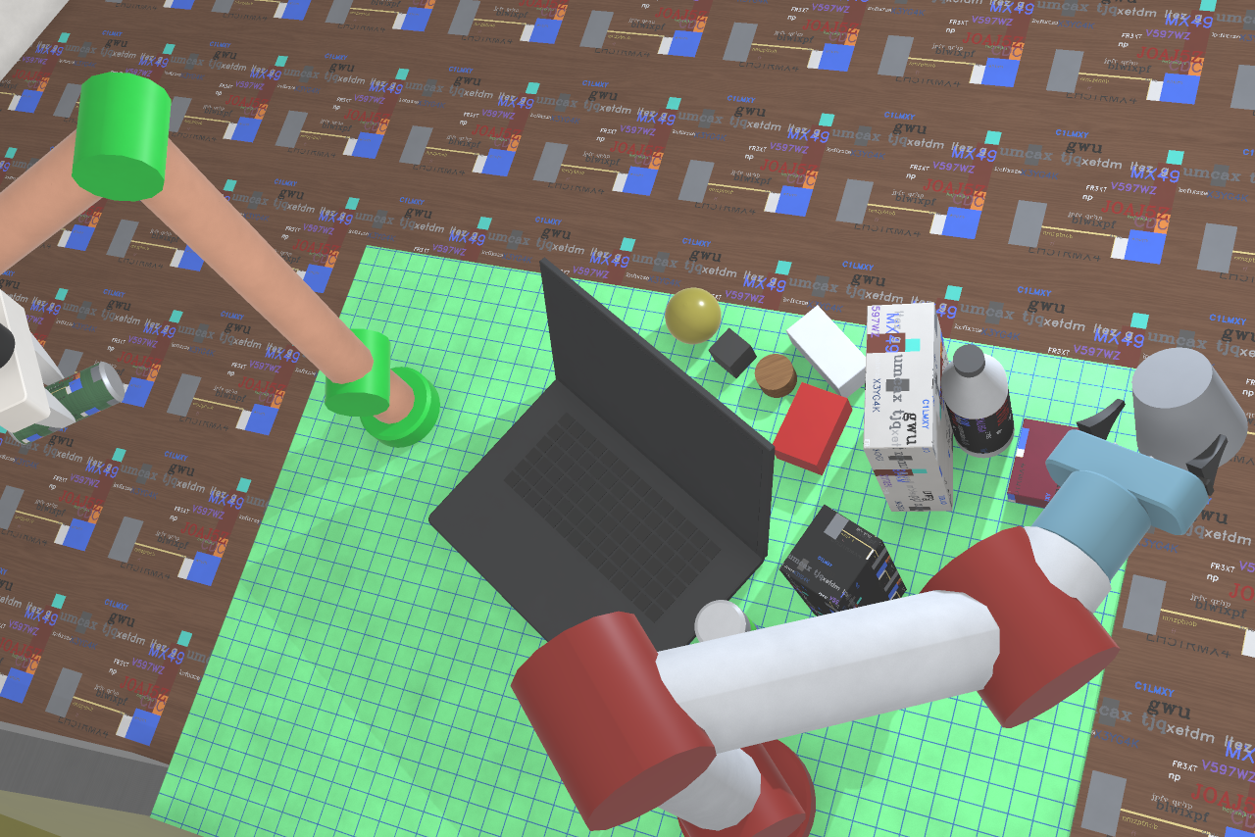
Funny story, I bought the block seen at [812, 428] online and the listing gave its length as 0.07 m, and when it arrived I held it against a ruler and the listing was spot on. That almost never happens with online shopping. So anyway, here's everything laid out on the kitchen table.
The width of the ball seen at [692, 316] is 0.05 m.
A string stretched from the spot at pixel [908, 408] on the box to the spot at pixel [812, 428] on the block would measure 0.17 m.
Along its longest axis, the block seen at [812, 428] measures 0.07 m.
